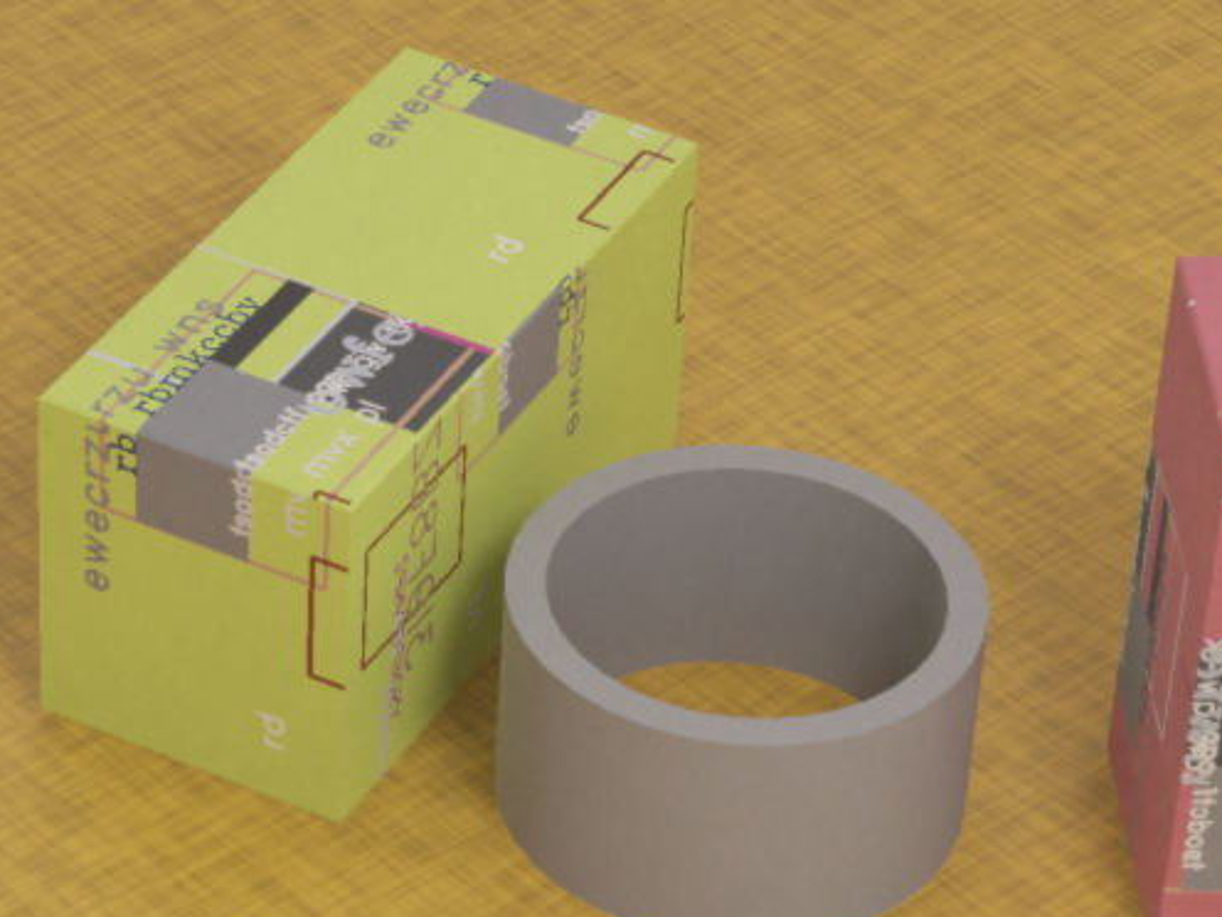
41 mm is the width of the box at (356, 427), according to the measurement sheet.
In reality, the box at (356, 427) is 41 mm wide.
